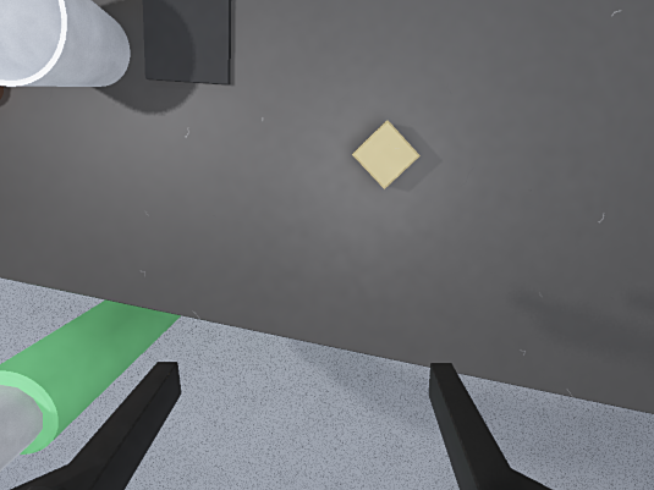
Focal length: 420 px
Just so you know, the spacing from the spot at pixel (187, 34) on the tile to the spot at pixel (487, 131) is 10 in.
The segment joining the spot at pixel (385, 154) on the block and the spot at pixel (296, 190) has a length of 3 in.
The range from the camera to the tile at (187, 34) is 13 in.
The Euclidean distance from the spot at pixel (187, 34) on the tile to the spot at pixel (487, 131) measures 10 in.
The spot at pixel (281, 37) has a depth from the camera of 13 in.
